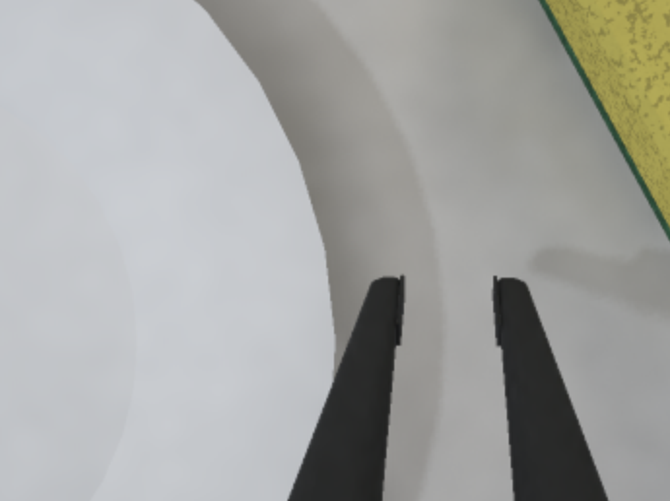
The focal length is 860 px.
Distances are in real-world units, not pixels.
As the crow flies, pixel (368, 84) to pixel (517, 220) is 4.1 centimetres.
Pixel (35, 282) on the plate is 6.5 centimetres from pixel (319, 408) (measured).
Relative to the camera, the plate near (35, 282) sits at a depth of 18.2 centimetres.
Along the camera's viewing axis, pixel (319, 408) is 16.2 centimetres out.
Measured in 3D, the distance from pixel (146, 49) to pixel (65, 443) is 8 centimetres.
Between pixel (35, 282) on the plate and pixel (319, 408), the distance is 6.5 centimetres.
